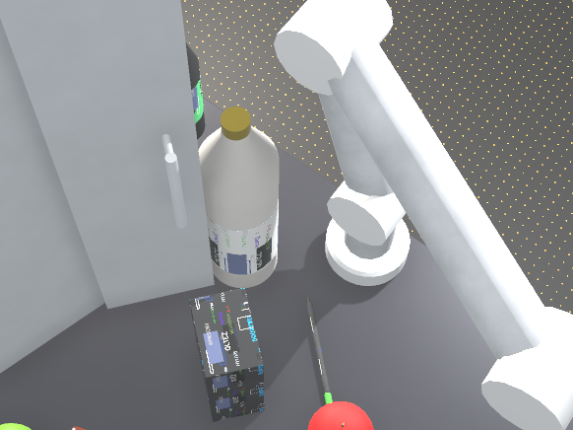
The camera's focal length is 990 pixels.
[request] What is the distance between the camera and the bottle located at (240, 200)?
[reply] Along the camera's viewing axis, the bottle located at (240, 200) is 1034 millimetres out.
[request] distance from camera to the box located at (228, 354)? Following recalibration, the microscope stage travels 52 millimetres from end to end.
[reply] The camera is separated from the box located at (228, 354) by 1025 millimetres.
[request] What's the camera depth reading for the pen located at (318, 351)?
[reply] The range from the camera to the pen located at (318, 351) is 1185 millimetres.
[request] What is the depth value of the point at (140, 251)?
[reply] Relative to the camera, the point at (140, 251) sits at a depth of 1104 millimetres.
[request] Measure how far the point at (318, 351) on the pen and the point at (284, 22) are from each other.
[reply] A string stretched from the point at (318, 351) on the pen to the point at (284, 22) would measure 1258 millimetres.
